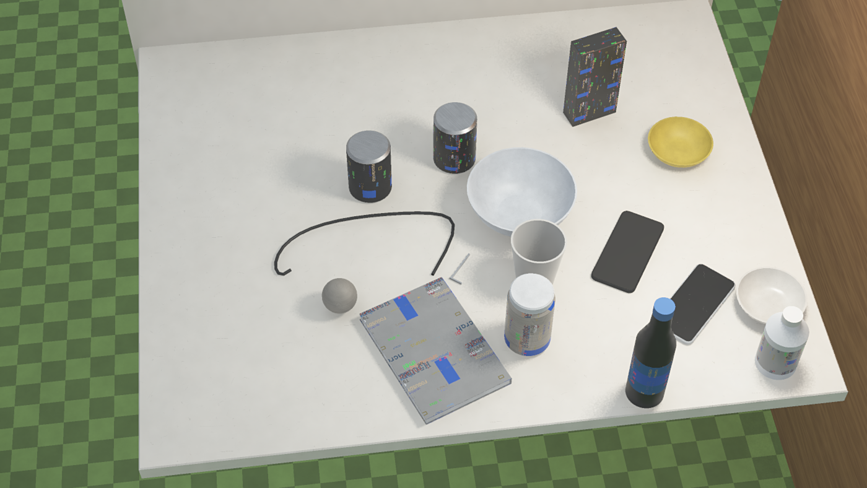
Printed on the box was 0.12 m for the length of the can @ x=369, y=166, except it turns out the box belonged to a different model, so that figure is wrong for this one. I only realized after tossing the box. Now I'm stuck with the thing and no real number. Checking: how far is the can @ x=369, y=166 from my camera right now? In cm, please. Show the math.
Real size ≈ 12.4 cm
Edges: (367, 130), (370, 202)
Size in pixels = sqrt((370 - 367)^2 + (202 - 130)^2) = 72 px
Focal length ≈ 1410 px
Depth = focal length * real size / size in pixels = 1410 * 12.4 / 72 = 242.8 cm
